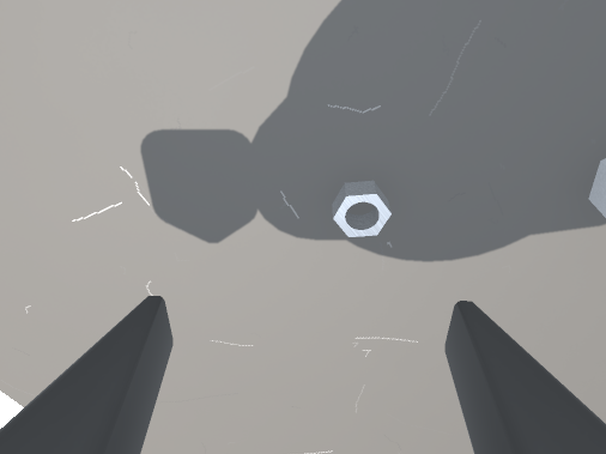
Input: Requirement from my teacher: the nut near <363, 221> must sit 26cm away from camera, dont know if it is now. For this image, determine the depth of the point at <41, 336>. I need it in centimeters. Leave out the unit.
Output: 16
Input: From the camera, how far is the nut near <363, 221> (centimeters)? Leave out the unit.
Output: 12.8
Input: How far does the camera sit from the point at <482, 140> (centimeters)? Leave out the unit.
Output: 11.7
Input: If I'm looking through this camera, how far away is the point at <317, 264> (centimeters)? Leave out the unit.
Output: 14
